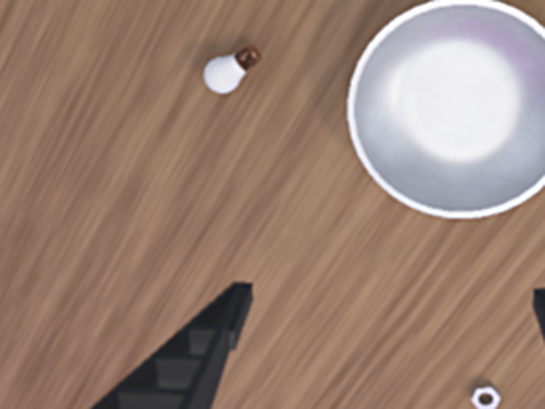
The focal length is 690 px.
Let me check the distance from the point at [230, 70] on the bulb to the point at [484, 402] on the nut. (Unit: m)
0.274 metres.
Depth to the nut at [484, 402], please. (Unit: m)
0.463 metres.
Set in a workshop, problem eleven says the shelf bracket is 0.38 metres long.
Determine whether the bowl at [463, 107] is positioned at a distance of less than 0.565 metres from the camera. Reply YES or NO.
YES.
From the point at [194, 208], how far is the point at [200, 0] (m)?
0.134 metres.
